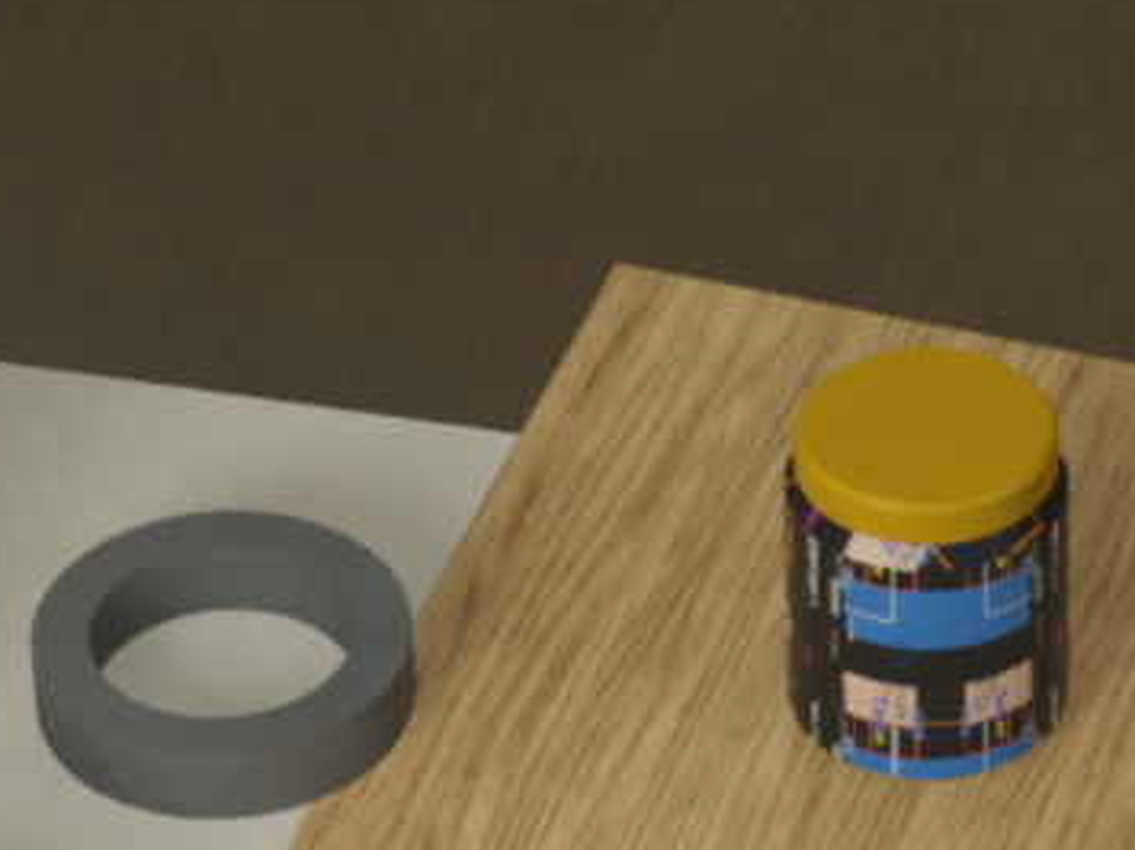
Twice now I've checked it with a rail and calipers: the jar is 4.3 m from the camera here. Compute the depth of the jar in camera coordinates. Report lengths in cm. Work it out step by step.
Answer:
Distance from the camera = 430.0 cm (from the question)
Answer: 430.0 cm
